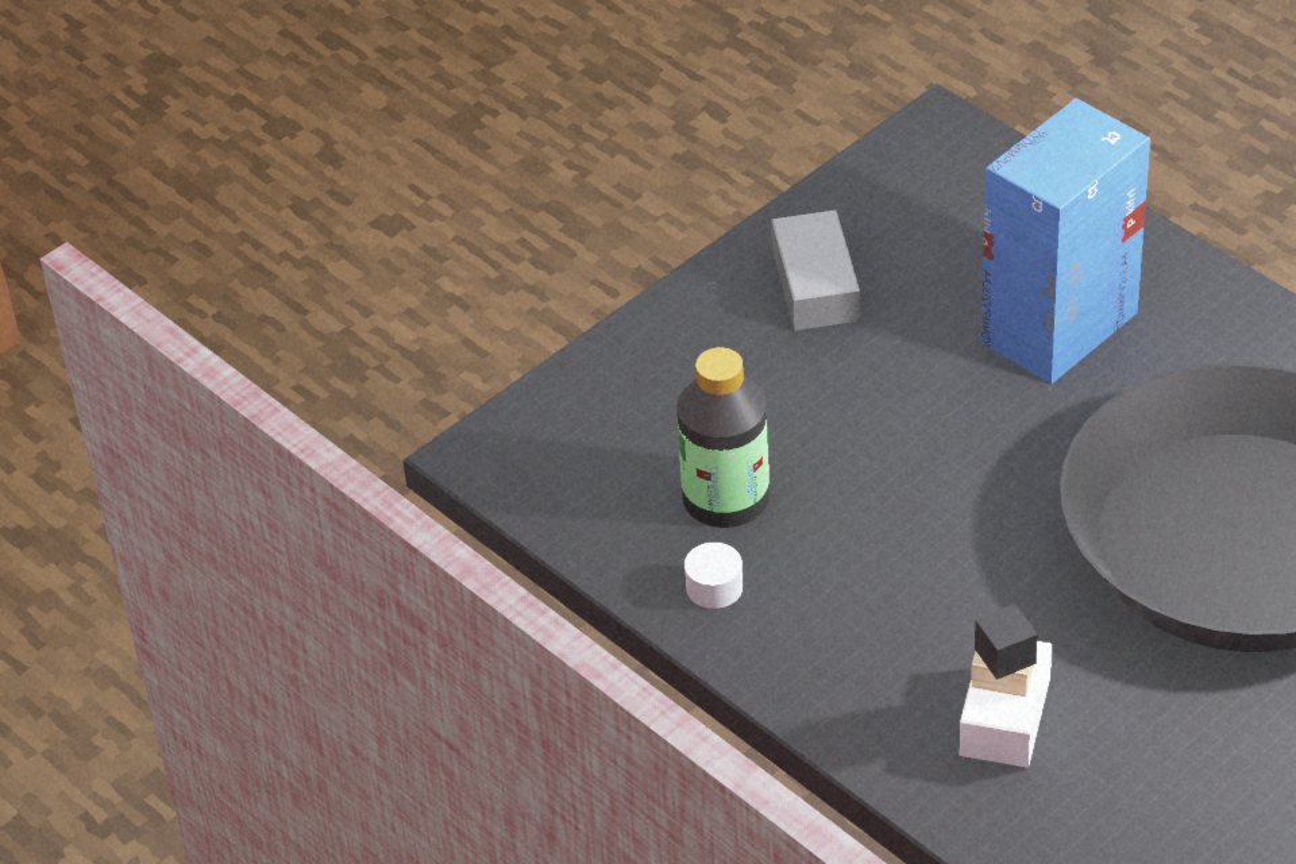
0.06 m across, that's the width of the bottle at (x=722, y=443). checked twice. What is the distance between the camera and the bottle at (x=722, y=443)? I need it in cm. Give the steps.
Physical size = 6.0 cm (from the question)
Opposite edges: (679, 439), (767, 436)
Size in pixels = √((767 - 679)² + (439 - 436)²) = 88 px
Focal length ≈ 3380 px
Depth = focal length · physical size / size in pixels = 3380 · 6.0 / 88 = 230.5 cm
